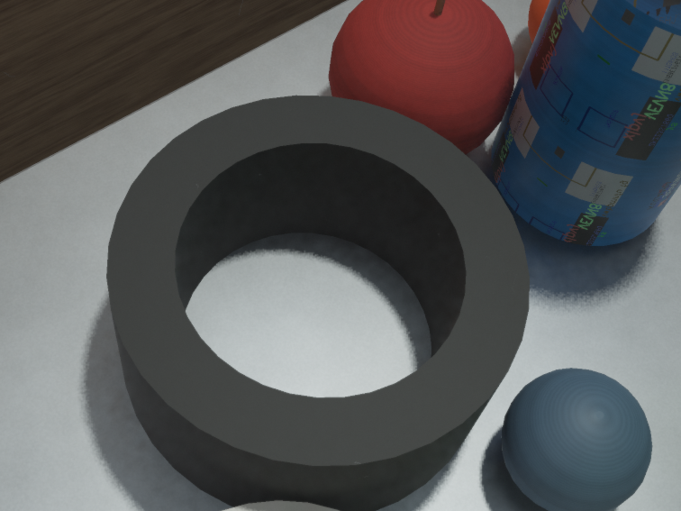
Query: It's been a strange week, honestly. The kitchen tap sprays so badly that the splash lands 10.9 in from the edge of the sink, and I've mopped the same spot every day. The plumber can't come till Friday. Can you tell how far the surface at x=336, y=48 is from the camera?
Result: 12.2 in
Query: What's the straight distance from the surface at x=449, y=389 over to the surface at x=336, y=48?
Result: 4.8 in
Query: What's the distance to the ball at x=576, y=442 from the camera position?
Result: 9.9 in
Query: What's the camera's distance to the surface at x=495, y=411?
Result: 11.6 in
